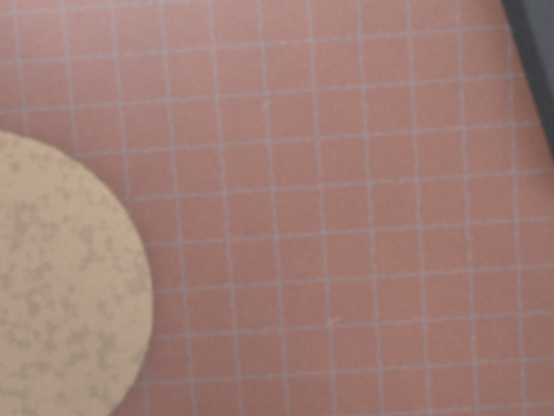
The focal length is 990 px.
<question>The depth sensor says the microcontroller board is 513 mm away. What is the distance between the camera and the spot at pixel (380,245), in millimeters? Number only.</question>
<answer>303</answer>
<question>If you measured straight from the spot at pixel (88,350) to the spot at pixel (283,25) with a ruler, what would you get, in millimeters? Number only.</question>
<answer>114</answer>
